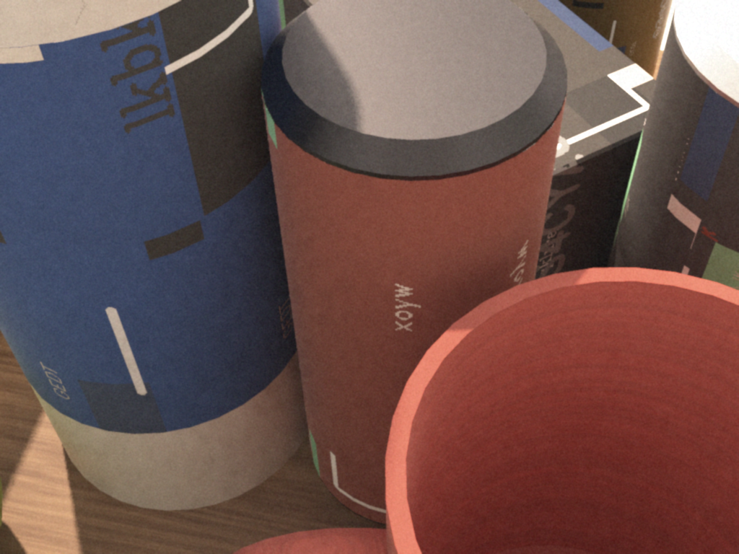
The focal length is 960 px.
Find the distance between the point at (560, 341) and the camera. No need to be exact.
17 centimetres
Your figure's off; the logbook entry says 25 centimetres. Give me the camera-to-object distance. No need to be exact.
25 centimetres
